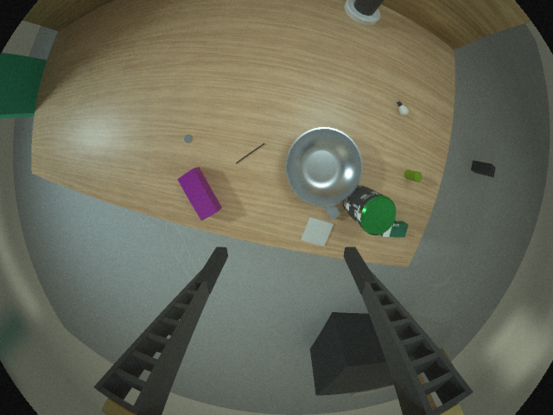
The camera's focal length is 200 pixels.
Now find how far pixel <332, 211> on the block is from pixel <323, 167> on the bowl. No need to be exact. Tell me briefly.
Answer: Approximately 9 cm.
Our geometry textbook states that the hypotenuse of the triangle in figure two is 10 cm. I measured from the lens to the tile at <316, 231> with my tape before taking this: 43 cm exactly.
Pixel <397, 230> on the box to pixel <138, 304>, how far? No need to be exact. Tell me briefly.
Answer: It comes to 211 cm.
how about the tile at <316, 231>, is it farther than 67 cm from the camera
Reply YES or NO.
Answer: NO.
